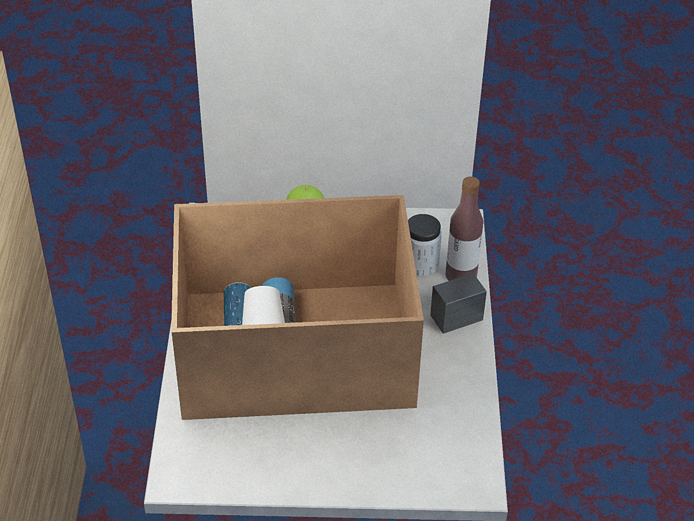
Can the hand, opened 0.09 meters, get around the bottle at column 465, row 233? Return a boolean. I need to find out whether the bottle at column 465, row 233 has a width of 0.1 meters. true
